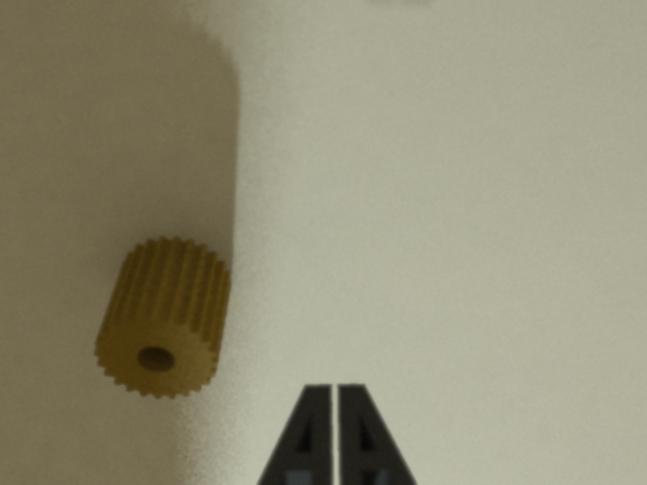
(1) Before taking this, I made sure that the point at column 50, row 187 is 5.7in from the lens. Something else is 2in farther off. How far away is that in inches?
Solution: 7.7
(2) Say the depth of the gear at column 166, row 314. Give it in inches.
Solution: 5.4
